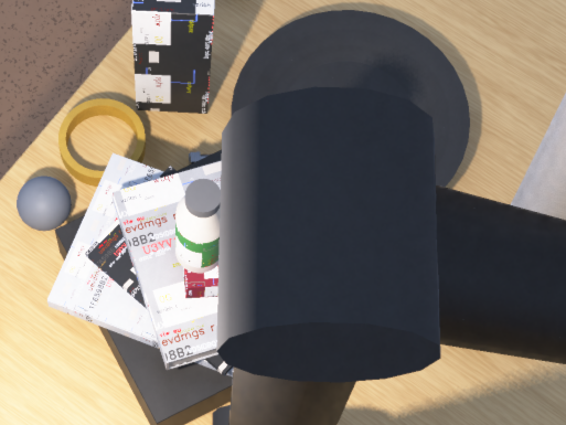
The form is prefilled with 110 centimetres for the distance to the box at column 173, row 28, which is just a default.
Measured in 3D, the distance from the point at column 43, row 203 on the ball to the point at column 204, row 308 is 22 centimetres.
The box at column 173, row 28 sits 126.4 centimetres from the camera.
